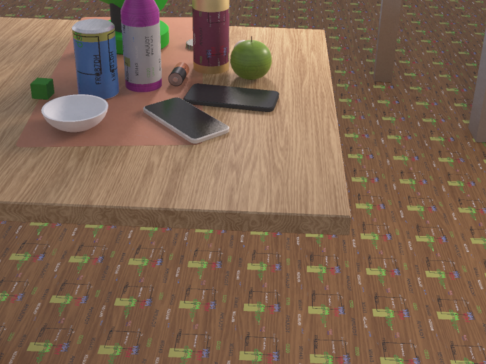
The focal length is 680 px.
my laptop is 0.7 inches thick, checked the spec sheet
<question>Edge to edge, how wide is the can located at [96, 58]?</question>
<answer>Roughly 2.5 inches.</answer>
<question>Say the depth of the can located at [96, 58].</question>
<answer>Roughly 42.3 inches.</answer>
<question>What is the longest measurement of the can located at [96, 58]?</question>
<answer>Roughly 4.9 inches.</answer>
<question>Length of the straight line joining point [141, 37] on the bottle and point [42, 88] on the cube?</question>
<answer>Roughly 7.1 inches.</answer>
